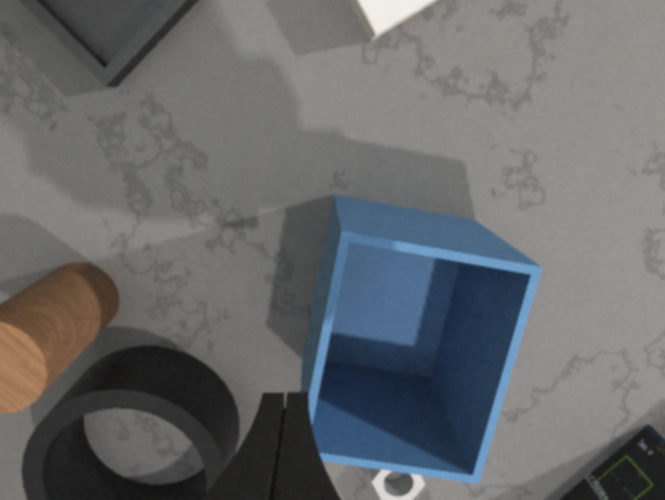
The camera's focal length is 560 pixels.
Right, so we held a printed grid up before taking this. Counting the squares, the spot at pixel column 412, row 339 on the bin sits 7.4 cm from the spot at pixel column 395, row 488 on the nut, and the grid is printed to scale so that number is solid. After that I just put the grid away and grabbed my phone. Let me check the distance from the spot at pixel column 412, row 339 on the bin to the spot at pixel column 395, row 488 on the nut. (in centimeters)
7.4 cm

